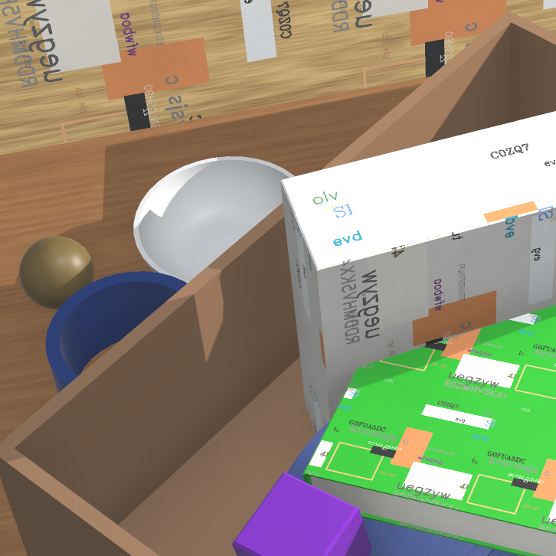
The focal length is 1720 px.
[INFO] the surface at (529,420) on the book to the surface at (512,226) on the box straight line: 0.093 m
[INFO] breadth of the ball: 0.041 m
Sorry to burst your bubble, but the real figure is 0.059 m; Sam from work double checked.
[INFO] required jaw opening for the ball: 0.059 m
